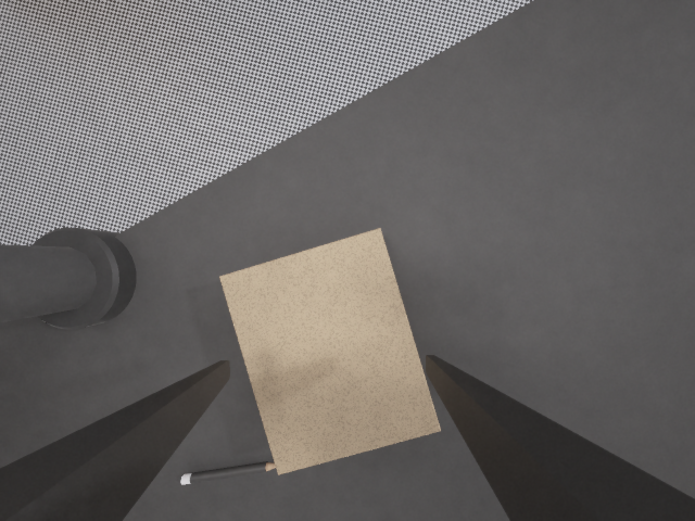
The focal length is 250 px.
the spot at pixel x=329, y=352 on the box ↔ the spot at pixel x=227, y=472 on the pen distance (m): 0.161
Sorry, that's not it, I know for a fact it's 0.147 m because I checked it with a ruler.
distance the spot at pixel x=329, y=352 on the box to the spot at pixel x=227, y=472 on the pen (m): 0.147
